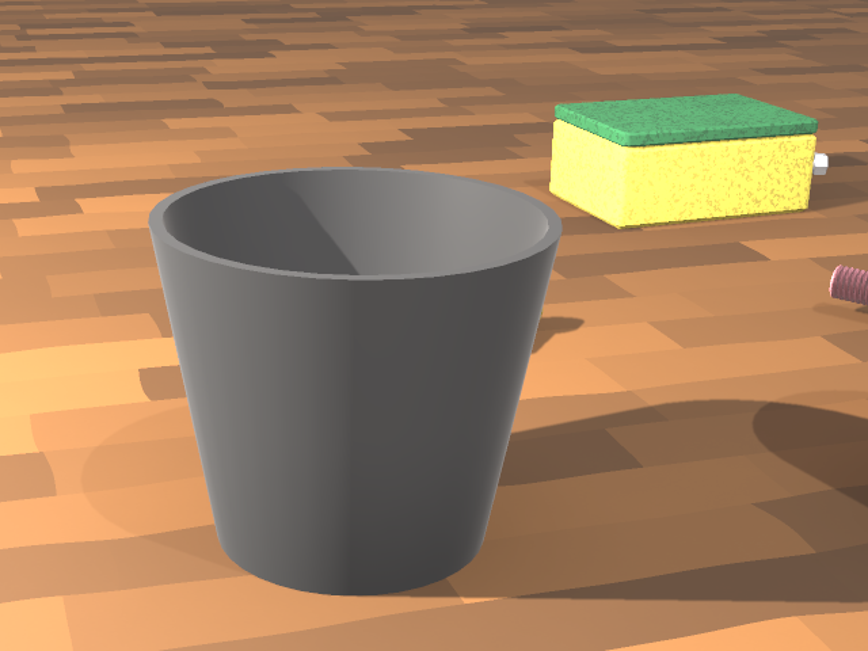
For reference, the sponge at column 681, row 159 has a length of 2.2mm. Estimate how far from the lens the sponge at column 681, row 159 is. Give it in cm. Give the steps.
2.2mm can't be right, so I'll go by the picture.
True size: about 11.1 cm
Endpoints: (551, 168), (814, 153)
Apparent size = sqrt((814 - 551)^2 + (168 - 153)^2) = 263 px
Focal length: about 1450 px
Depth = focal length * true size / apparent size = 1450 * 11.1 / 263 = 61.2 cm
